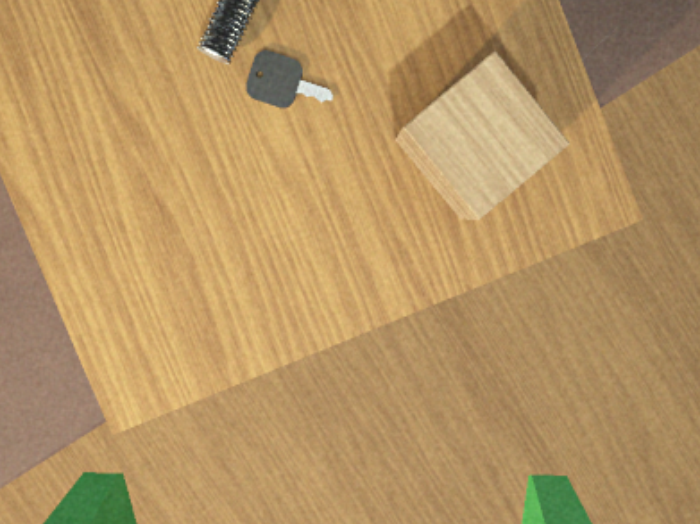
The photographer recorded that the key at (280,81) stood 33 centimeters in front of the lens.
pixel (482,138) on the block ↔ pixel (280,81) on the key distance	10.7 centimeters
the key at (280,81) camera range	33 centimeters
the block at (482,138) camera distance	28.4 centimeters
